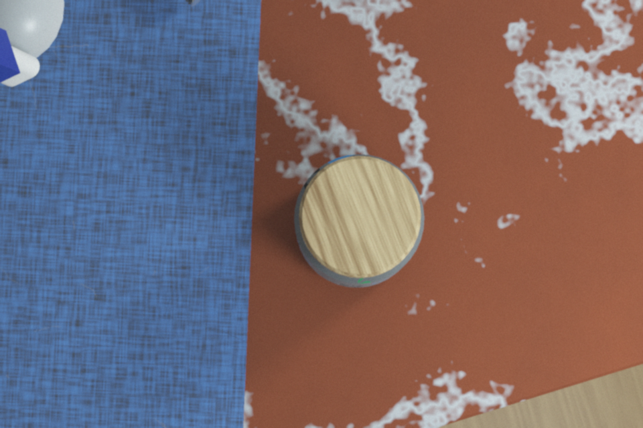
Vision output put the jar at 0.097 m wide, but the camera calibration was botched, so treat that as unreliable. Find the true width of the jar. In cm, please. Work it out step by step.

Distance ≈ 96.4 cm
Opposite edges: (294, 221), (423, 221)
Size in the image = 423 − 294 = 129 px
Focal length ≈ 1590 px
Actual size = distance × size in the image ÷ focal length = 96.4 × 129 ÷ 1590 = 7.8 cm
